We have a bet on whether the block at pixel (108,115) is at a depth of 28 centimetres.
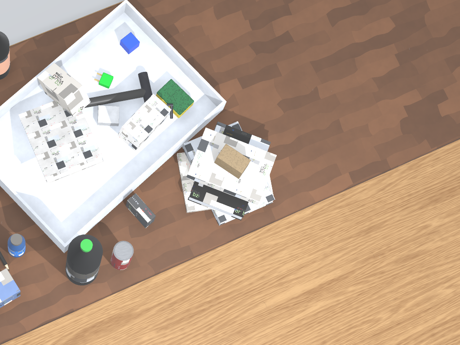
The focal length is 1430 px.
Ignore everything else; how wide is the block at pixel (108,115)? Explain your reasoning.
Distance from the camera ≈ 391.2 cm
Endpoints: (98, 115), (118, 116)
Size in pixels = √((118 − 98)² + (116 − 115)²) = 20 px
Physical size = distance from the camera × size in pixels / focal length = 391.2 × 20 / 1430 = 5.5 cm
